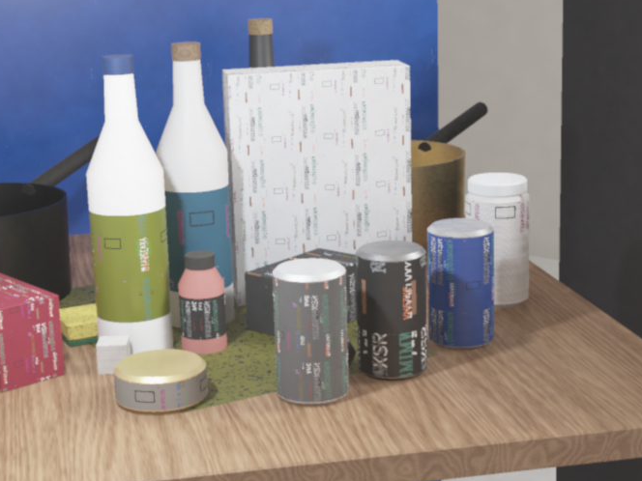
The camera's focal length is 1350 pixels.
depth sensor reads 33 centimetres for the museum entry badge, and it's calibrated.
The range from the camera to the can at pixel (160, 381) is 119.3 centimetres.
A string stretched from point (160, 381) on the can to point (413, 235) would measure 58.2 centimetres.
